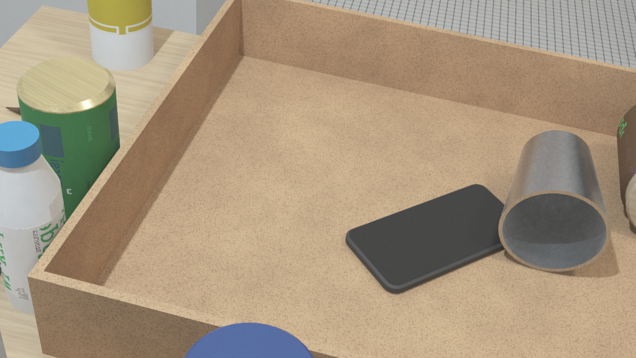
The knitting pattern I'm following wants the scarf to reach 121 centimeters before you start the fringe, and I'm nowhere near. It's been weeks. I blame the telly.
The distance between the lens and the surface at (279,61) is 82 centimeters.
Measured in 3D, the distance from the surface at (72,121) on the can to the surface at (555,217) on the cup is 38 centimeters.
